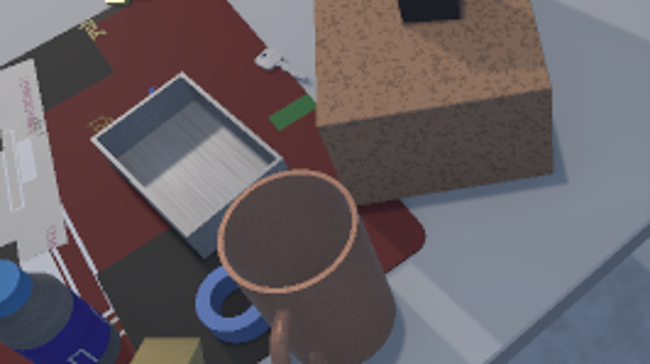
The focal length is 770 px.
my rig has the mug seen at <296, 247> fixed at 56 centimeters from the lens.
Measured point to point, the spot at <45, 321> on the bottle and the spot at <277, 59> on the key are 31.5 centimeters apart.
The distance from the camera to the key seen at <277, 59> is 73.3 centimeters.
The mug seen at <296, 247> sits 56 centimeters from the camera.
